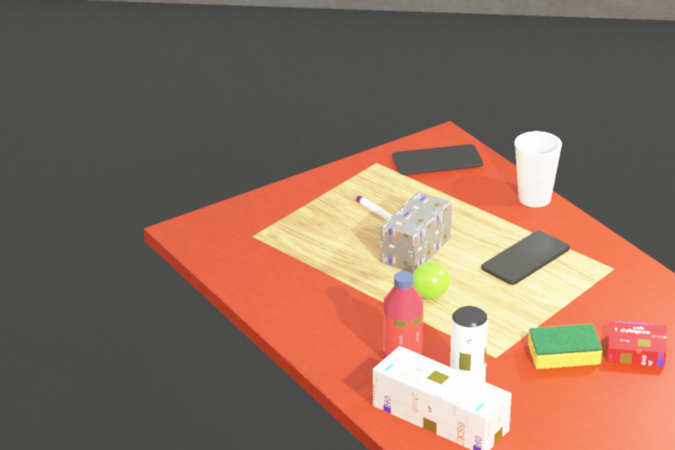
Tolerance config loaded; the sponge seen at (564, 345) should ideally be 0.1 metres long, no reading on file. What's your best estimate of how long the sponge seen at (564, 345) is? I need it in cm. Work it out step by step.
Distance from the camera ≈ 265.3 cm
Endpoints: (530, 348), (600, 343)
Apparent size = √((600 - 530)² + (348 - 343)²) = 70 px
Focal length ≈ 1730 px
Real size = distance from the camera · apparent size / focal length = 265.3 · 70 / 1730 = 10.7 cm
